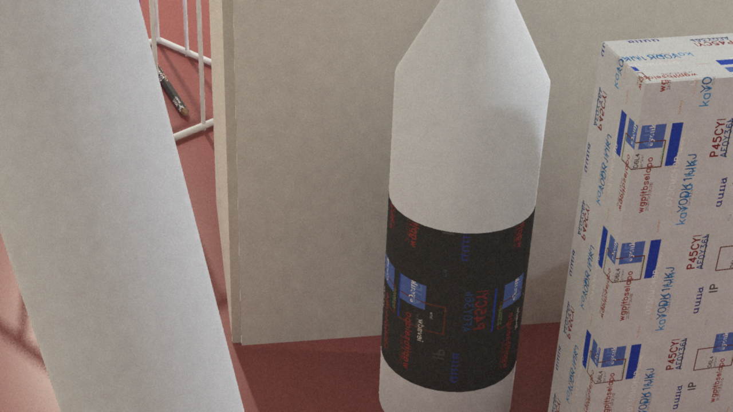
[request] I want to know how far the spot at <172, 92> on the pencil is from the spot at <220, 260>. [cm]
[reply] roughly 29.9 cm
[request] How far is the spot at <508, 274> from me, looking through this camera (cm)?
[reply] roughly 68.8 cm
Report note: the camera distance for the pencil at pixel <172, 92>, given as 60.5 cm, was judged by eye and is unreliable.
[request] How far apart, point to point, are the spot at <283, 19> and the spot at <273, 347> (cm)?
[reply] roughly 24.2 cm
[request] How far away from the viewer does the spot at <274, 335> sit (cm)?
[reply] roughly 82 cm
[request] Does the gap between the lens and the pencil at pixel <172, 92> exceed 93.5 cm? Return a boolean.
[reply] true
